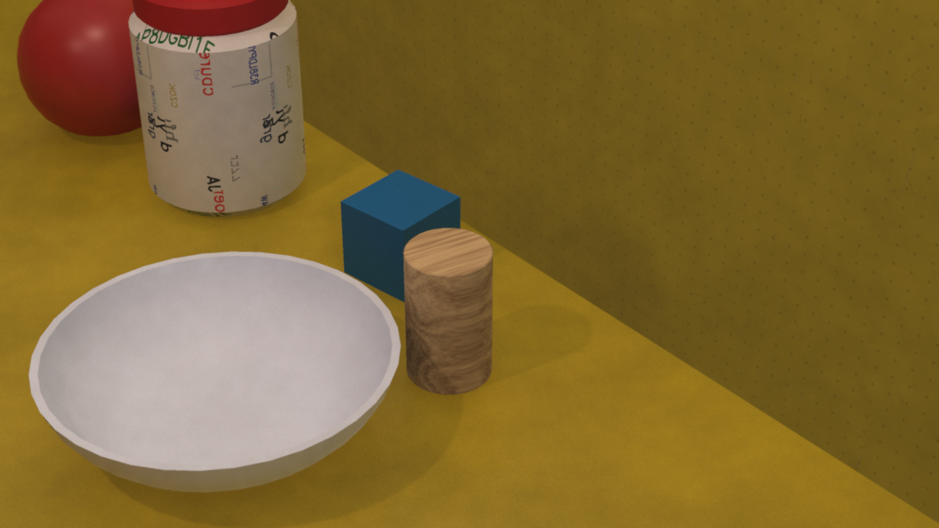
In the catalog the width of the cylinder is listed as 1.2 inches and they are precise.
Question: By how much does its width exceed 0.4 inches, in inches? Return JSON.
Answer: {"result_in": 0.8}

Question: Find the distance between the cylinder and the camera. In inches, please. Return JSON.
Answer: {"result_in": 21.6}

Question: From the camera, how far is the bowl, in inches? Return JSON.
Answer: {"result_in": 22.6}

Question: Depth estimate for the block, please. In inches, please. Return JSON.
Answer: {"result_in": 23.7}

